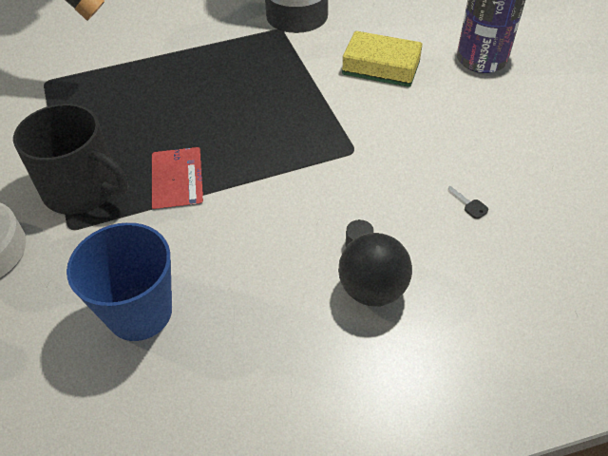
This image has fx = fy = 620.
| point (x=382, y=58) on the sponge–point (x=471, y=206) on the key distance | 9.3 inches. |
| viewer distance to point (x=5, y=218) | 24 inches. |
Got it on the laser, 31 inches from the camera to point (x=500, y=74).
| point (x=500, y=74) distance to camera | 31 inches. |
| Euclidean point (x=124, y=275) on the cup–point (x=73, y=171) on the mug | 4.7 inches. |
